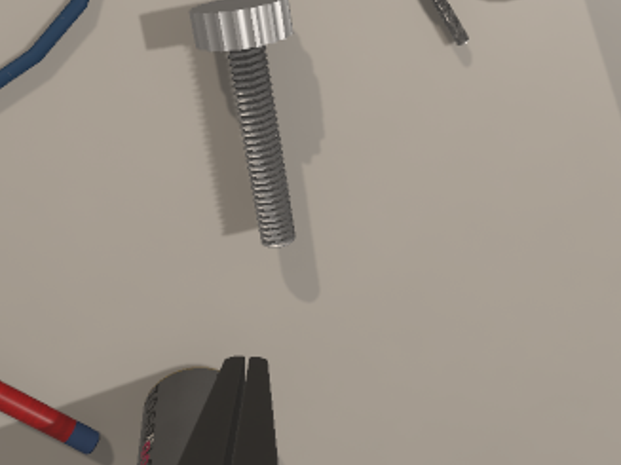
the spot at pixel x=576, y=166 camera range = 33.7 cm
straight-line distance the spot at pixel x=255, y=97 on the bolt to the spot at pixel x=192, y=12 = 4 cm
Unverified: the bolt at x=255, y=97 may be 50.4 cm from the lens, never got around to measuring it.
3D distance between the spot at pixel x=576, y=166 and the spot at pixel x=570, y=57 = 5.3 cm
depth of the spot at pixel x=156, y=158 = 30.6 cm
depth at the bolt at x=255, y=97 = 27.5 cm
